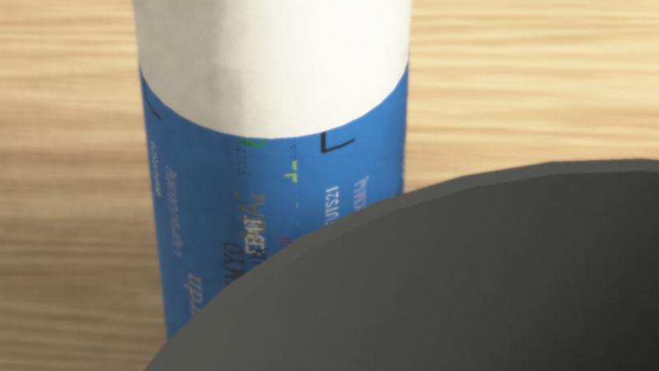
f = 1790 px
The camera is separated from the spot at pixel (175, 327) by 35.2 centimetres.
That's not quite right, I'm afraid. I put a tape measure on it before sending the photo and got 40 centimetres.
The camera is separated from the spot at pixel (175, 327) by 40 centimetres.
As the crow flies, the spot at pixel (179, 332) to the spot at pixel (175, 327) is 10 centimetres.
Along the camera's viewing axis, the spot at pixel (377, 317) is 33.8 centimetres out.
